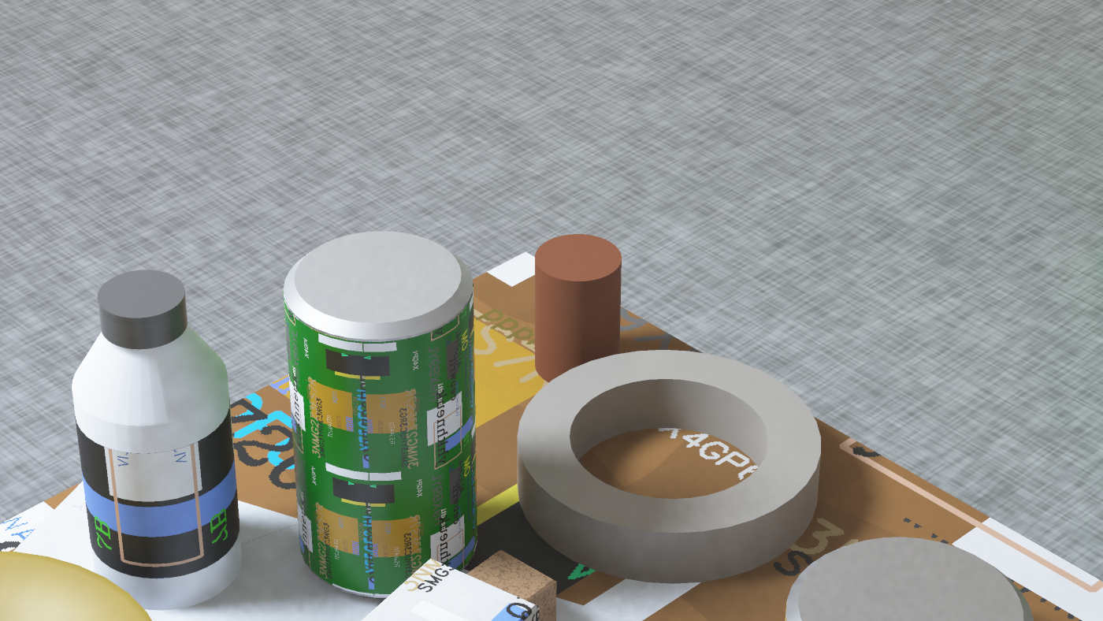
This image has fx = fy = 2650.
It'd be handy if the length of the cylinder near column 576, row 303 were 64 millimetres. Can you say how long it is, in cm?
Along its longest axis, the cylinder near column 576, row 303 measures 5.3 centimeters.
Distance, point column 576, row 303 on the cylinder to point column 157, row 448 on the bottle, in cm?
Measured point to point, point column 576, row 303 on the cylinder and point column 157, row 448 on the bottle are 20.5 centimeters apart.
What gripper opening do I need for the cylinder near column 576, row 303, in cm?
The width across the cylinder near column 576, row 303 works out to 3.4 centimeters.
